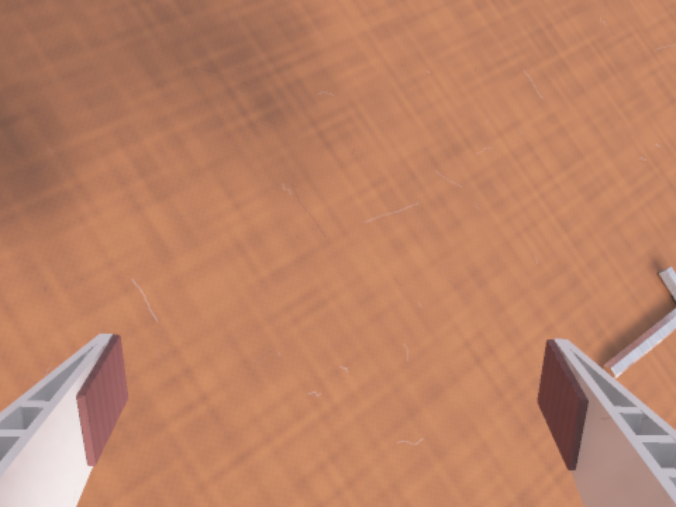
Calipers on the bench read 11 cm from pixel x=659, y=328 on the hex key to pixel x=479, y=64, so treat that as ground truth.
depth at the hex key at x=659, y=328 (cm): 22.6
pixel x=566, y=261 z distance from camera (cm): 22.7
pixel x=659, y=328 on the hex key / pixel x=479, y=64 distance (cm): 11
